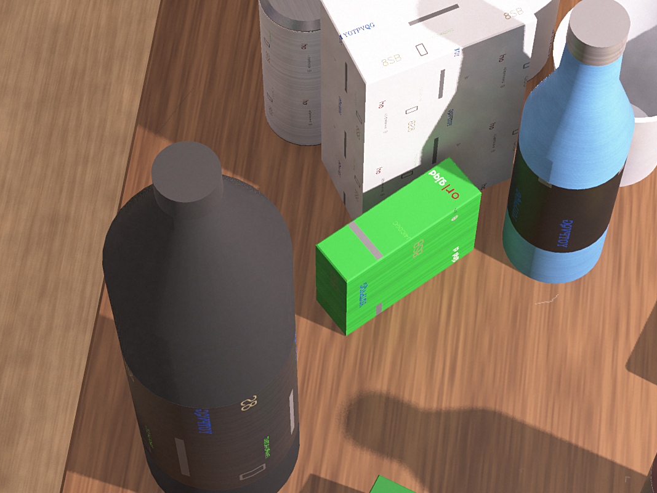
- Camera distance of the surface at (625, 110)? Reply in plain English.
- The distance from the camera to the surface at (625, 110) is 102.3 cm.
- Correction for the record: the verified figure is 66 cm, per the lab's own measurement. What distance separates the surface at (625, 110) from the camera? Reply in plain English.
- In camera coordinates, the surface at (625, 110) has a depth of 66 cm.
